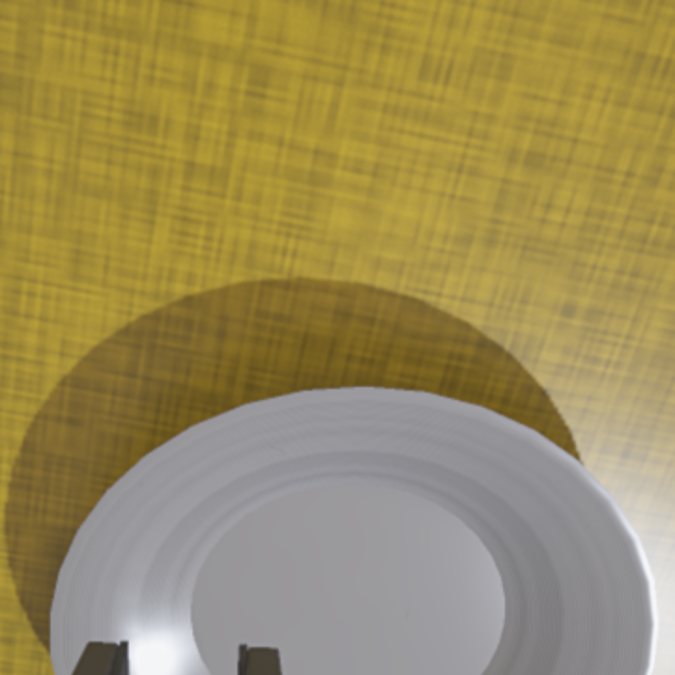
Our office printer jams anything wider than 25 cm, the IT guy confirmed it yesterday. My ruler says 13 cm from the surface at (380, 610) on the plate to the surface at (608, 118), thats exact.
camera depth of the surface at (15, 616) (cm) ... 20
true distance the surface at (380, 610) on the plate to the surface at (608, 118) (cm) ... 13
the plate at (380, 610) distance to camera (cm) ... 20
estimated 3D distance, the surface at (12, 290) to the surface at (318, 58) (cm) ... 8
